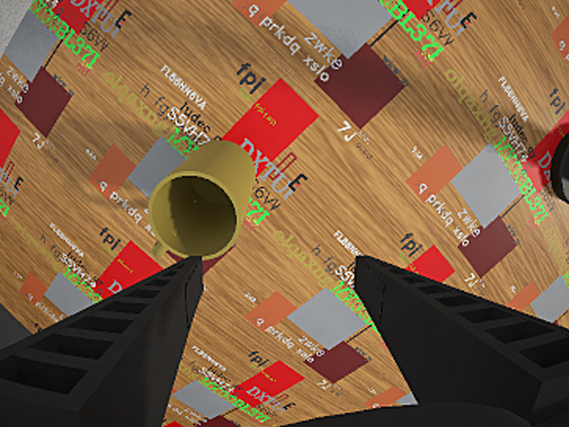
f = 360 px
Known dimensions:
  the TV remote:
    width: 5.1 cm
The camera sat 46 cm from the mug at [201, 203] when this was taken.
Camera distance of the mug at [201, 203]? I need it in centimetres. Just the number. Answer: 46
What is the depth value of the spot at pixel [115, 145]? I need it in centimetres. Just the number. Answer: 45
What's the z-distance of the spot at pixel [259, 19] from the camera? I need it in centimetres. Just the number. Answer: 39
